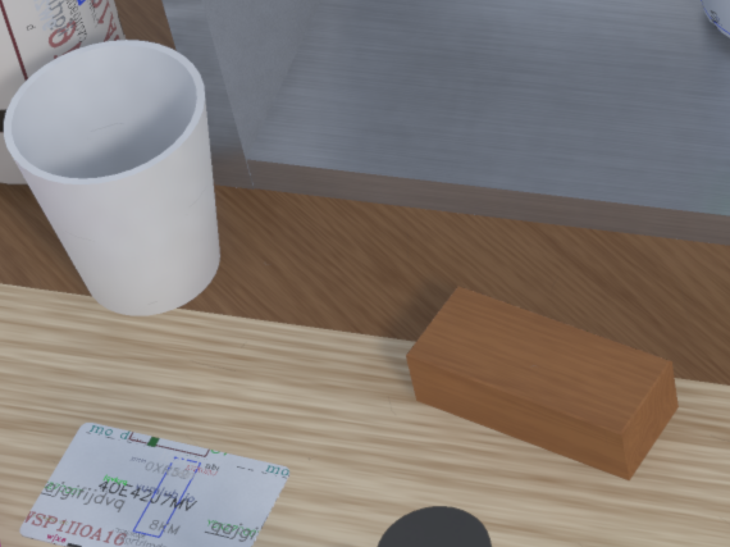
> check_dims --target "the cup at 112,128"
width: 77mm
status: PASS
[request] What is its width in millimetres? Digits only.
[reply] 77
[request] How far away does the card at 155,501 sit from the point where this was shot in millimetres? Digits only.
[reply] 1241
